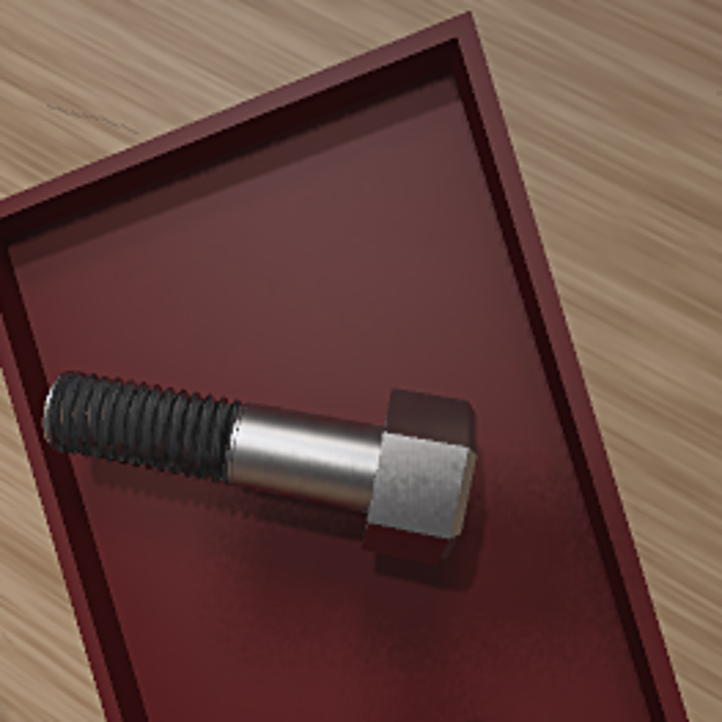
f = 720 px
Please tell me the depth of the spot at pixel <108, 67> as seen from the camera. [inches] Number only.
6
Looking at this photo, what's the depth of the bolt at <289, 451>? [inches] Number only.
5
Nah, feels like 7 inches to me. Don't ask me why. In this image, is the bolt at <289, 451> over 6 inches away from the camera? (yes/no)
no
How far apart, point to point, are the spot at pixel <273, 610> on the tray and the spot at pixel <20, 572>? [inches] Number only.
2
